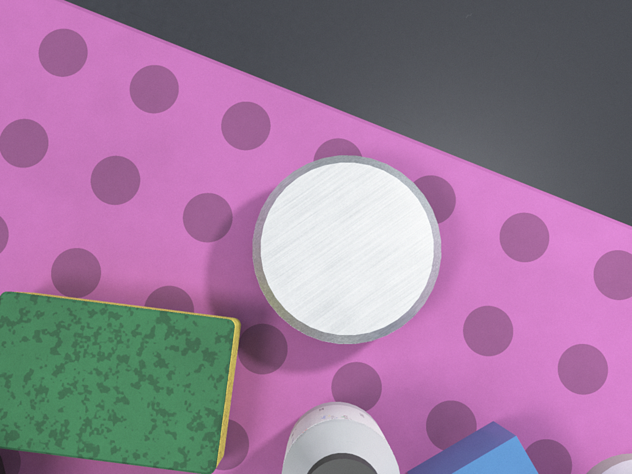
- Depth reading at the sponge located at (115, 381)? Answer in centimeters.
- 38.8cm.
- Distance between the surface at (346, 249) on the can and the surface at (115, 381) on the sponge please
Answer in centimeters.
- 11.6cm.
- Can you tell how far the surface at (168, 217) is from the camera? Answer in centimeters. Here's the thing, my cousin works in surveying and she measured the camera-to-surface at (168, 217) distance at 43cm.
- 43cm.
